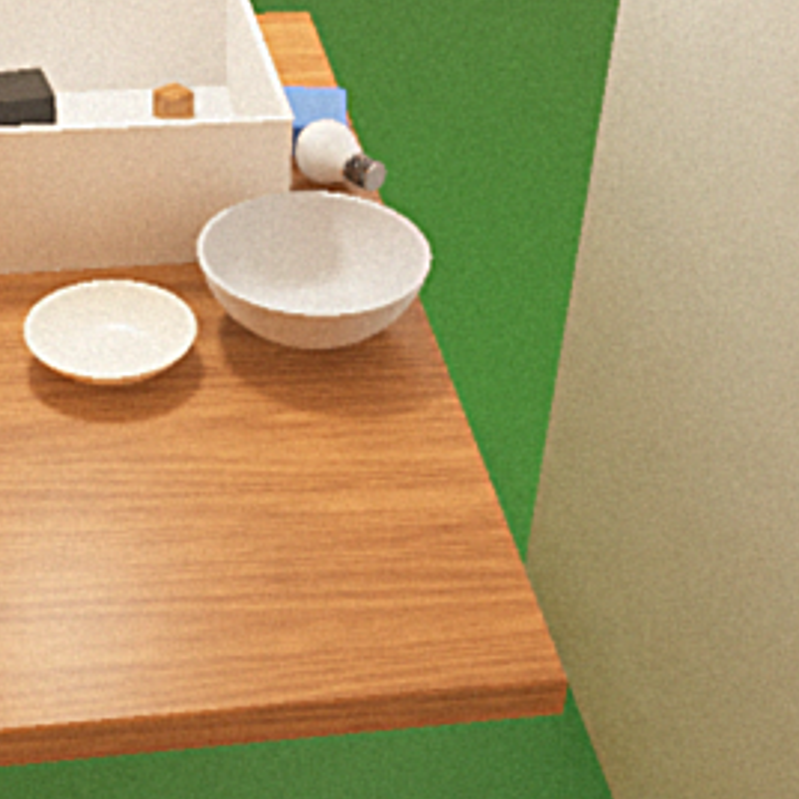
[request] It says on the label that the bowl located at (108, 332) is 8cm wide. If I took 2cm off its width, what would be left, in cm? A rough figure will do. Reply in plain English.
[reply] It works out to 6cm.
